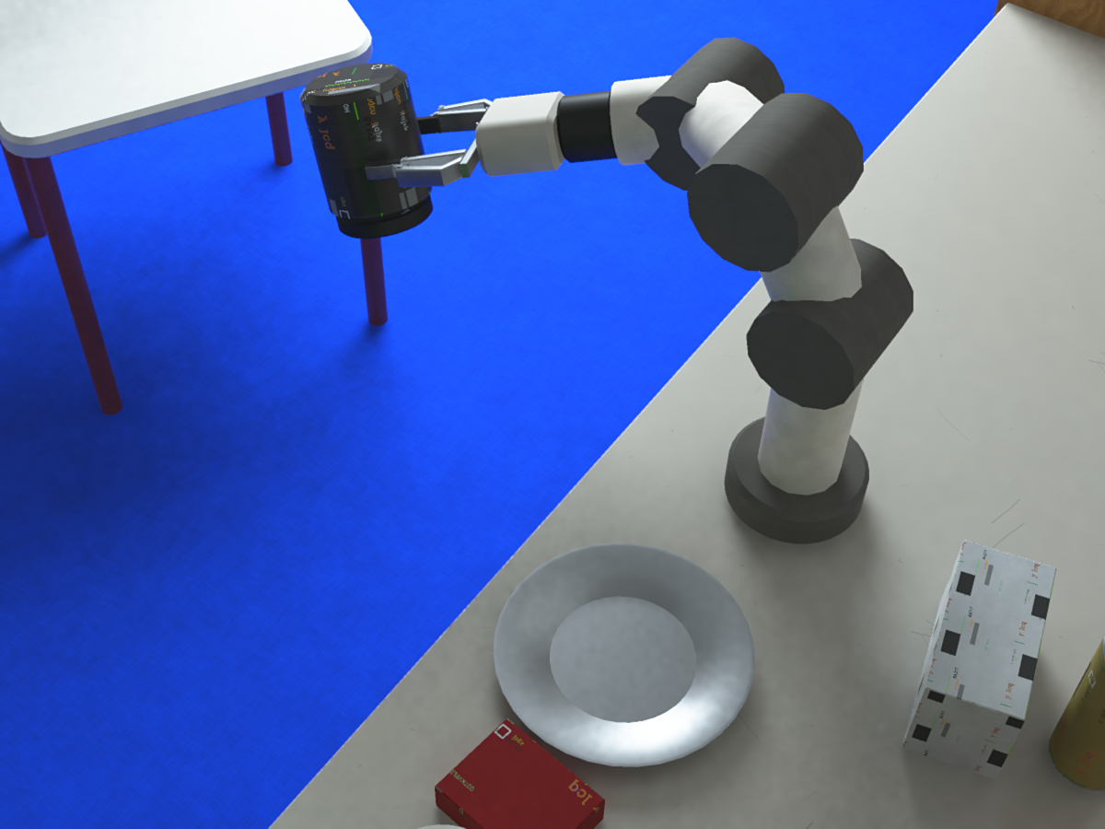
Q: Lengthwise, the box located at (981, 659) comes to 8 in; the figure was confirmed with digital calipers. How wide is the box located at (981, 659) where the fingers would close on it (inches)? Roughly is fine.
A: 4
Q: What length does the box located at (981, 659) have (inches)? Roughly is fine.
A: 8
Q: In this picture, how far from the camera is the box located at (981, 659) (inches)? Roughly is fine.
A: 54
